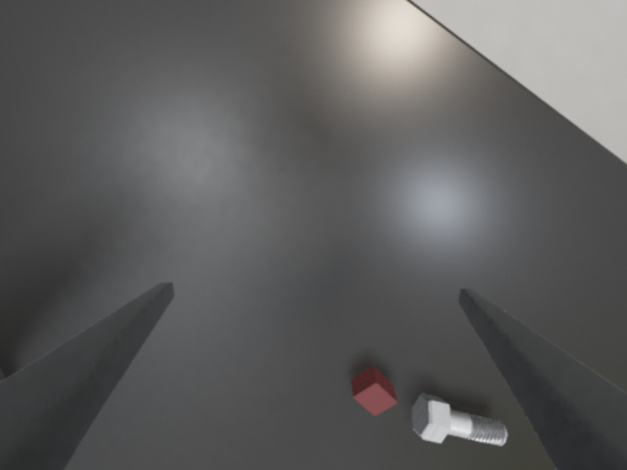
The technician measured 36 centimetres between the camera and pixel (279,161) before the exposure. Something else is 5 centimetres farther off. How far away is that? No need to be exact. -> 41 centimetres.
